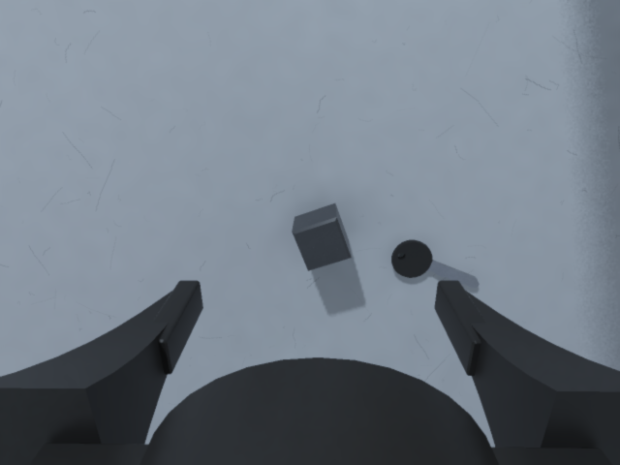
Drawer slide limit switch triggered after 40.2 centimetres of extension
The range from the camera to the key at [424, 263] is 20.1 centimetres.
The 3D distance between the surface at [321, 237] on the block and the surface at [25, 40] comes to 15.3 centimetres.
